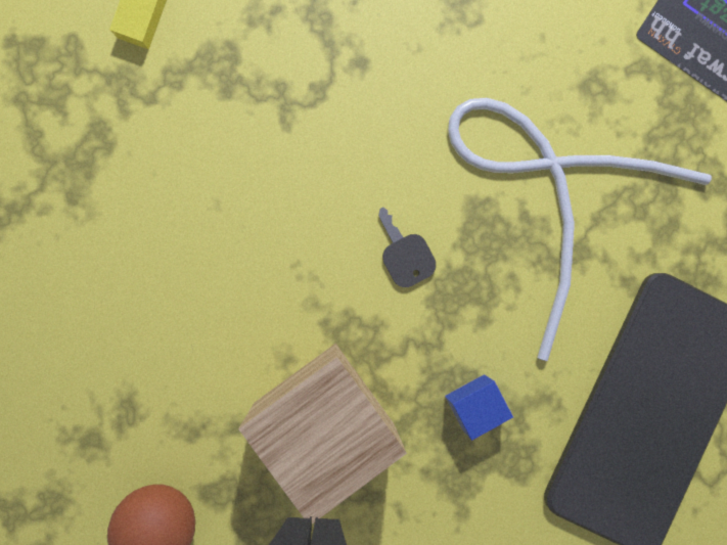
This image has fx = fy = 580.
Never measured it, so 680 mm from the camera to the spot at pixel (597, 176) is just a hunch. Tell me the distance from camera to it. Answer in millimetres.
334
